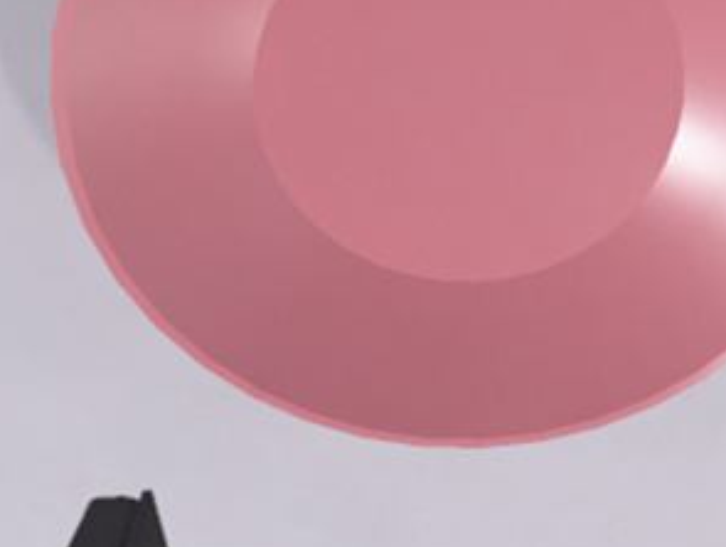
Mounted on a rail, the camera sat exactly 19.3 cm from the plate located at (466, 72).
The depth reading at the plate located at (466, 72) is 19.3 cm.
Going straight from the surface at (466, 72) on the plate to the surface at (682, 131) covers 4.1 cm.
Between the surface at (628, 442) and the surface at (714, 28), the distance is 10.1 cm.
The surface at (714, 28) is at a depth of 18.2 cm.
